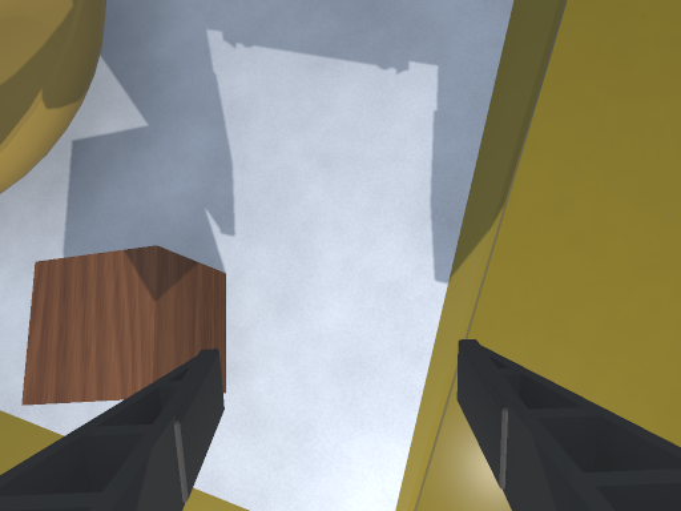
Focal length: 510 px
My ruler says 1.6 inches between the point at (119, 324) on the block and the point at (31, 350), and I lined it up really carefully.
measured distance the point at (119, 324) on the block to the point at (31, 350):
1.6 inches
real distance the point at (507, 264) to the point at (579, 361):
10.1 inches
